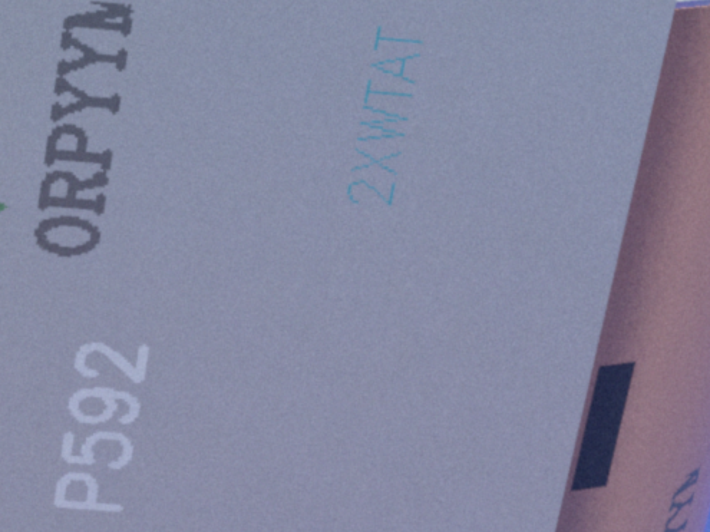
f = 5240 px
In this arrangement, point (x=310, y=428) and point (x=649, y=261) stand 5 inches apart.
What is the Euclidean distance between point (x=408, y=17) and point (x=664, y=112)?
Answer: Point (x=408, y=17) and point (x=664, y=112) are 5.7 inches apart.
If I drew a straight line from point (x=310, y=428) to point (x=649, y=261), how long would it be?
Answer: A straight line from point (x=310, y=428) to point (x=649, y=261) would be 5 inches long.
